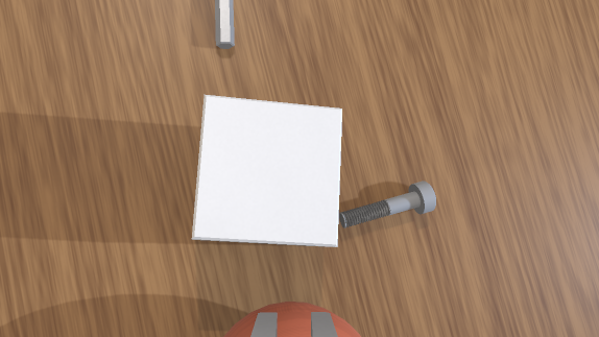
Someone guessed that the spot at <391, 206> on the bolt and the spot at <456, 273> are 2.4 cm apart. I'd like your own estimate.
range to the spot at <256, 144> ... 11.3 cm.
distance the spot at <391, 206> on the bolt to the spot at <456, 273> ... 3.2 cm.
